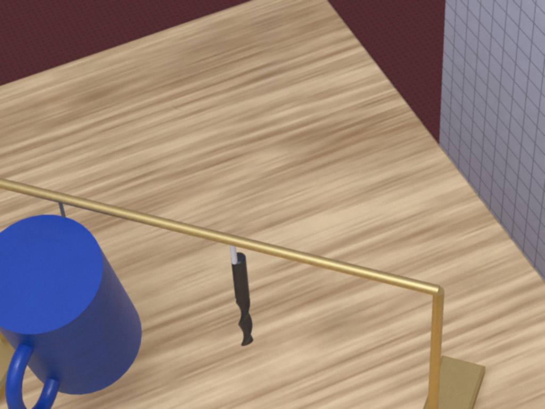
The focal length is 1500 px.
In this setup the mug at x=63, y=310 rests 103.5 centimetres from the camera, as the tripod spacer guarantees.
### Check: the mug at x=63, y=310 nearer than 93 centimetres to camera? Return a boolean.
false

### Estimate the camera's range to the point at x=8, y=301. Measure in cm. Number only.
104.4

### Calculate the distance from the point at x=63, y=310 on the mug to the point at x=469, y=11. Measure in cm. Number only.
73.4

